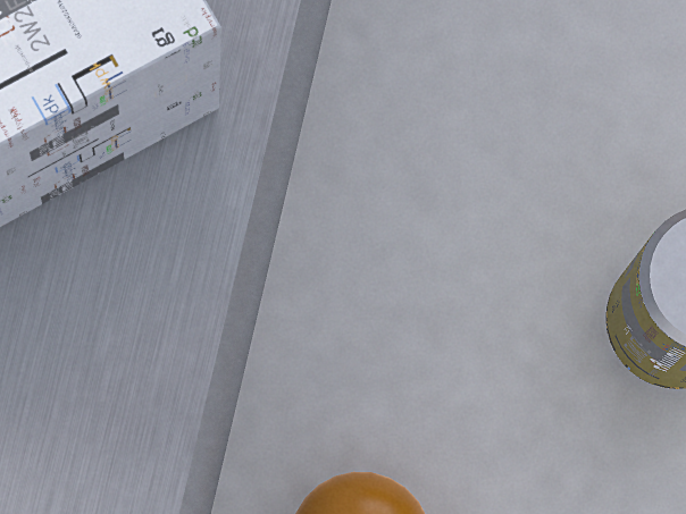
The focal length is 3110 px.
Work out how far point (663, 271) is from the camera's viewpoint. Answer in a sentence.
It's roughly 1355 mm from the lens.
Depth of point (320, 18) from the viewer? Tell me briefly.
Looks like 1342 mm.
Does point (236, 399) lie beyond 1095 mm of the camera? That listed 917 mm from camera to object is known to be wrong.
Yes.
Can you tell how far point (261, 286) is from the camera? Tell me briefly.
About 1407 mm.
